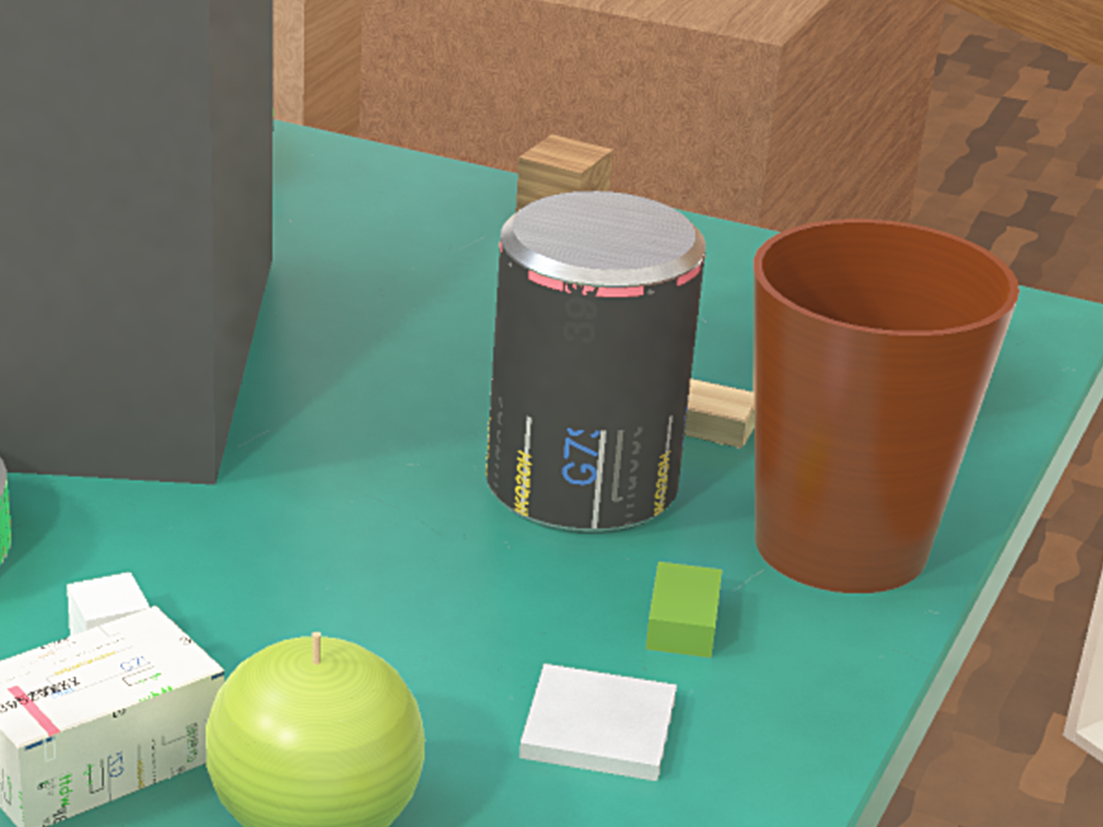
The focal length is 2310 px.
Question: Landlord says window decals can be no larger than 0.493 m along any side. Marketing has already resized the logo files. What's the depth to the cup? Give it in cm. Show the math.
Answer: Real size ≈ 7.6 cm
Opposite edges: (755, 406), (979, 406)
Size in the image = 979 − 755 = 224 px
Depth = focal length × real size / size in the image = 2310 × 7.6 / 224 = 78.4 cm
